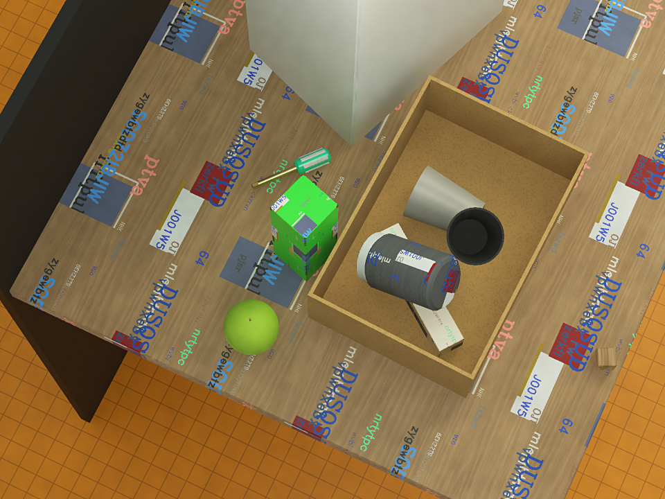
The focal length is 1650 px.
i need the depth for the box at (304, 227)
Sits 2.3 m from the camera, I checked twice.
2.3 m
